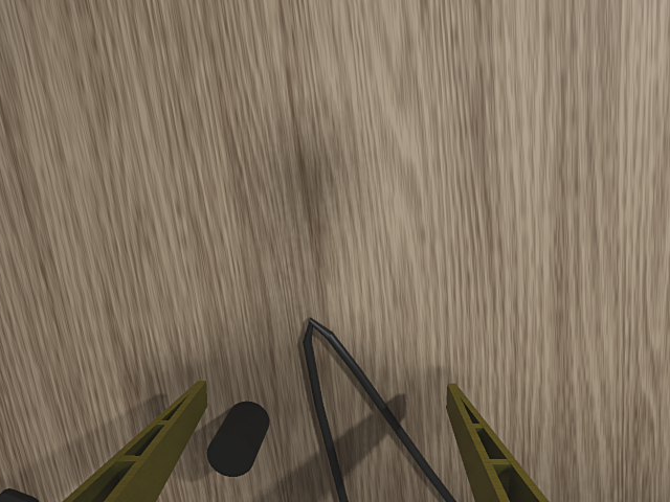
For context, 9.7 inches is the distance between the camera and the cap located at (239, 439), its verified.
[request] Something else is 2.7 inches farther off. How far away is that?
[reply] 12.4 inches
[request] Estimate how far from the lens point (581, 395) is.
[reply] approximately 10.1 inches
